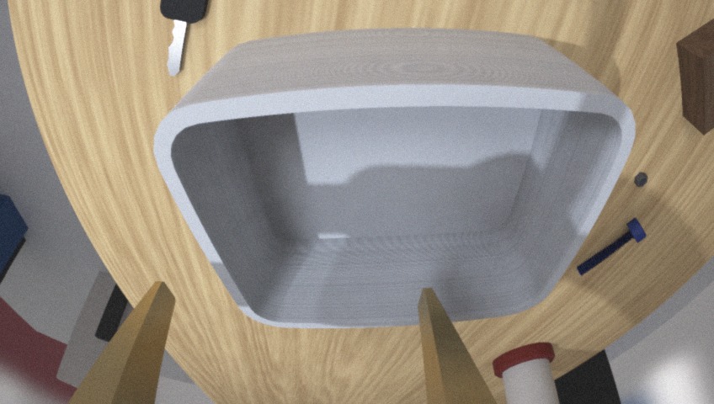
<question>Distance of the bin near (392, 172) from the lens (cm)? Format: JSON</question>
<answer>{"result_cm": 17.3}</answer>
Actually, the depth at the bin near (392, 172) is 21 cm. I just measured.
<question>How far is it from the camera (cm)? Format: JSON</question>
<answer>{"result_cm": 21}</answer>
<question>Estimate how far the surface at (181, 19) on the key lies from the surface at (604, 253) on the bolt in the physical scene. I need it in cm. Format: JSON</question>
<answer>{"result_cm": 38.5}</answer>
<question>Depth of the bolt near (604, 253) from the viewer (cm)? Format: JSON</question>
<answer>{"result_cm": 26.1}</answer>
